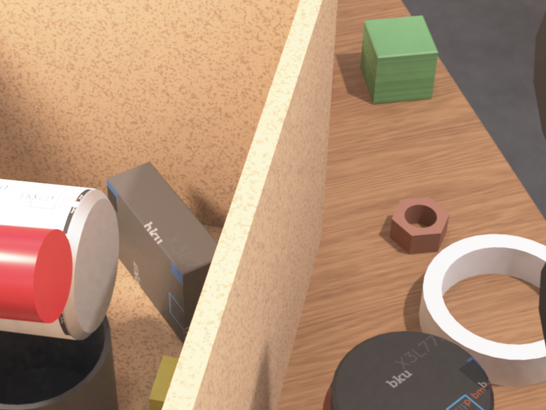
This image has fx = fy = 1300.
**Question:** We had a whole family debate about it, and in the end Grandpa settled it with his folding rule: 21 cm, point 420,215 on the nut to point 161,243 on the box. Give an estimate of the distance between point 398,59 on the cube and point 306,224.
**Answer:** 23.7 cm

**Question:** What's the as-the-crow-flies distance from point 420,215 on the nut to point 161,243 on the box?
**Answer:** 21 cm

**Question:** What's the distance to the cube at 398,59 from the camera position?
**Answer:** 99.8 cm

